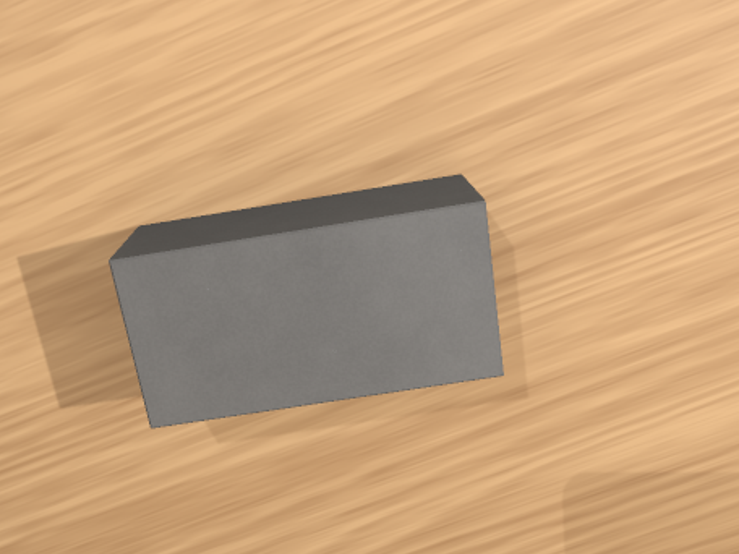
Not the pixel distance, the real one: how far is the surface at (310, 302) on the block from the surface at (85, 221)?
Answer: 7.3 centimetres or so.
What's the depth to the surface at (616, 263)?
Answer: That's 24.2 centimetres.
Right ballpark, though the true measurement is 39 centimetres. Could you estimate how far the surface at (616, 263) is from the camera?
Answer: Depth: 39 centimetres.
